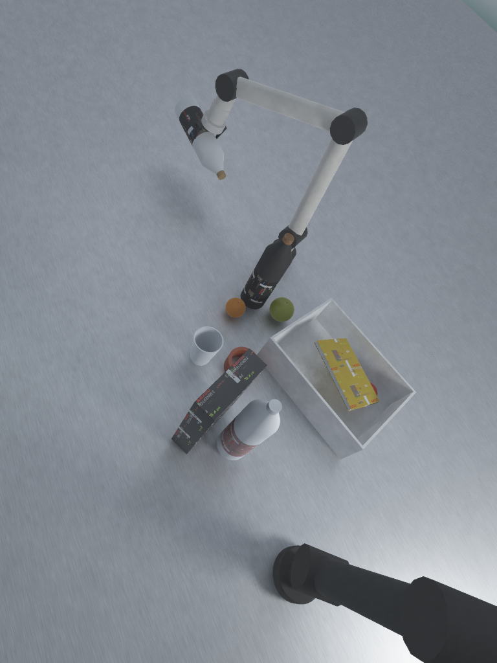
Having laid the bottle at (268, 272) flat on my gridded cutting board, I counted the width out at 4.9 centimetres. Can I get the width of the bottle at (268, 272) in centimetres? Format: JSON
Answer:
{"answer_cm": 4.9}
